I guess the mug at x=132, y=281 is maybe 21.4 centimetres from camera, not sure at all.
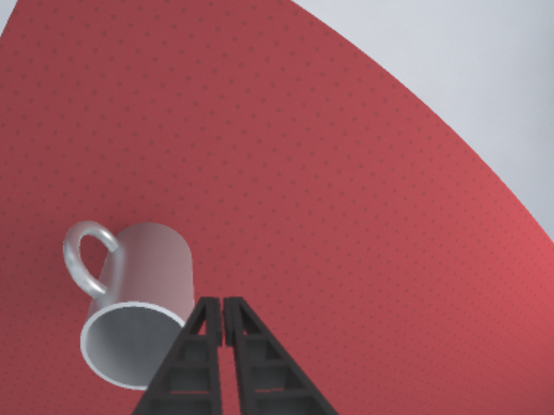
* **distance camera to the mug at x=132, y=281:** 22.4 centimetres
